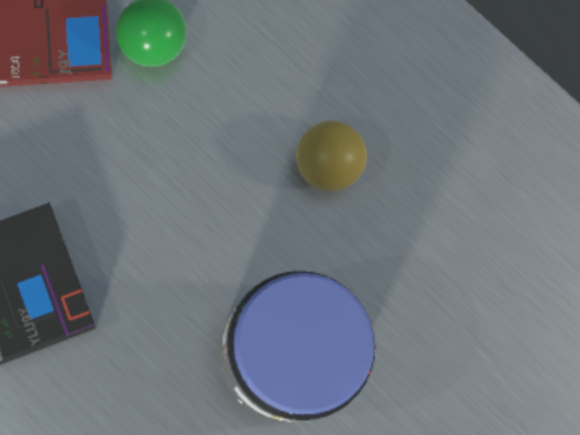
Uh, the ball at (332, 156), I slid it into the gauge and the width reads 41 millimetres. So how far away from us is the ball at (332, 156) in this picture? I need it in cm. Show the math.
True size ≈ 4.1 cm (your figure)
Opposite edges: (296, 156), (365, 156)
Apparent size = 365 − 296 = 69 px
Focal length ≈ 1540 px
Depth = focal length × true size / apparent size = 1540 × 4.1 / 69 = 91.5 cm
